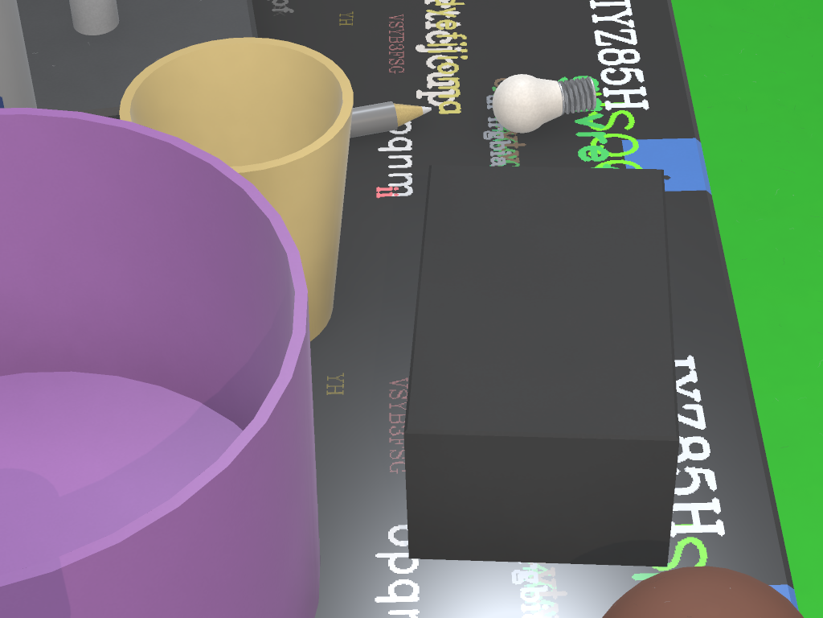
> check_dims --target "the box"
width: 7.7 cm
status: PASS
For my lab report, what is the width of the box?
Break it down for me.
Real size ≈ 7.7 cm (your figure)
There's nothing to calculate: the width is 7.7 cm.
